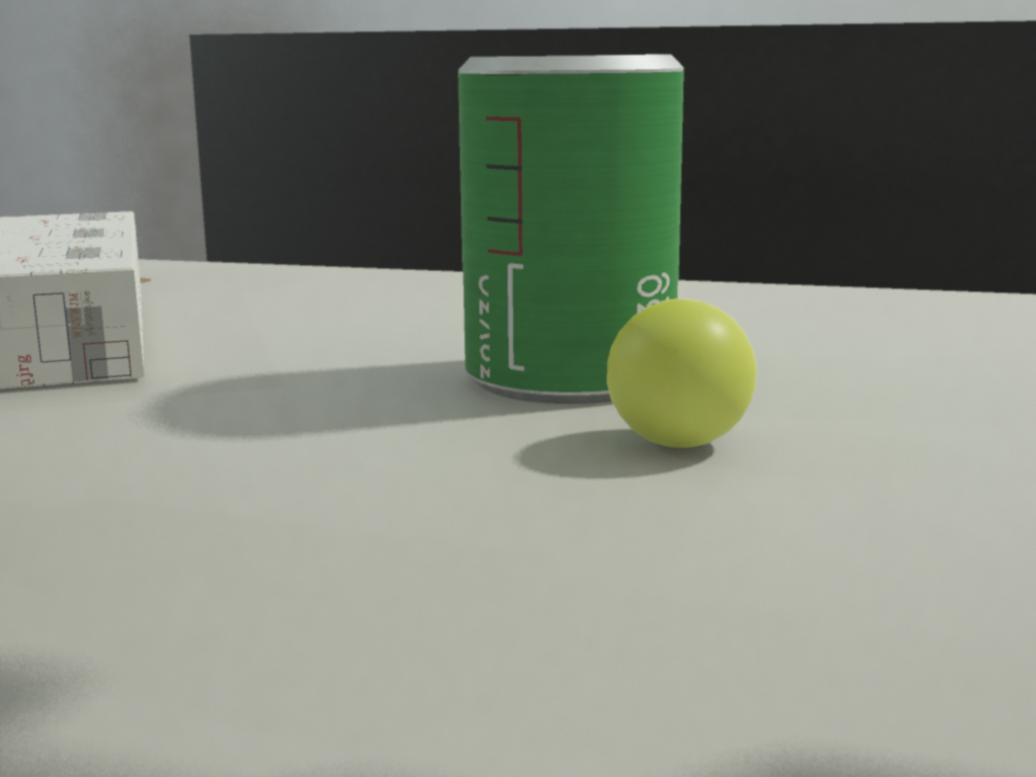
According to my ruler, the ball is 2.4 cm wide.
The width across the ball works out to 2.4 cm.
